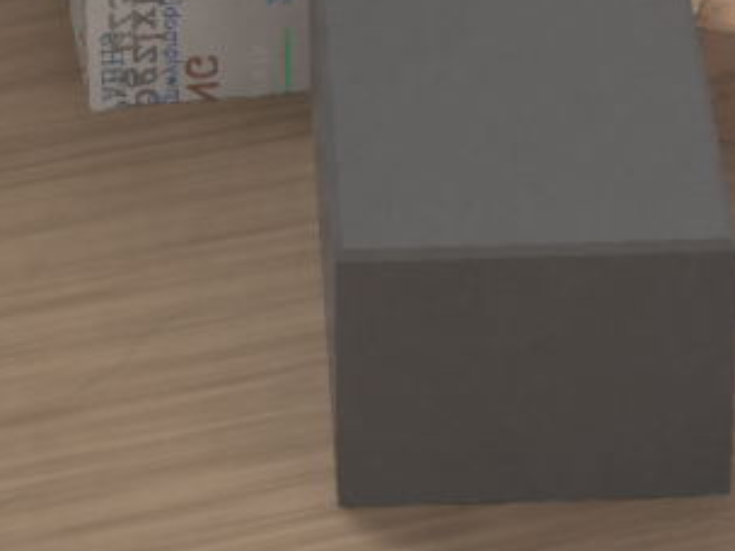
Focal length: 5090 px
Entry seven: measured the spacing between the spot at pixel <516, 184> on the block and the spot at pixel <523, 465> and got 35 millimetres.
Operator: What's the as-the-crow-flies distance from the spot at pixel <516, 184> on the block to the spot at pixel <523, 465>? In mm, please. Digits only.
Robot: 35
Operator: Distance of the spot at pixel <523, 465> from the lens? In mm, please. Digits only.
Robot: 629
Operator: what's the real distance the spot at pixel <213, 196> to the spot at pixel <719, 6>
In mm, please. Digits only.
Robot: 74
